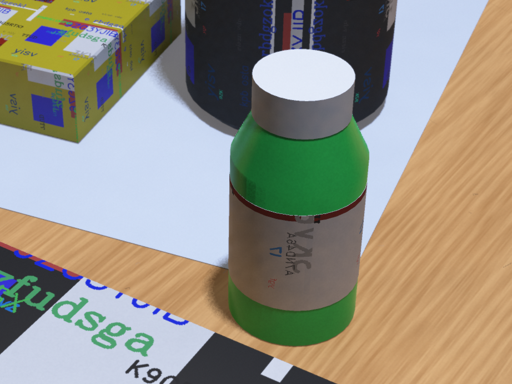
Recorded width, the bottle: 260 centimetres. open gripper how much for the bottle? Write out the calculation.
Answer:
260 centimetres can't be right, so I'll go by the picture.
Depth ≈ 36.2 cm
Endpoints: (229, 195), (365, 199)
Size in pixels = √((365 − 229)² + (199 − 195)²) = 136 px
Focal length ≈ 1180 px
Physical size = depth × size in pixels ÷ focal length = 36.2 × 136 ÷ 1180 = 4.2 cm
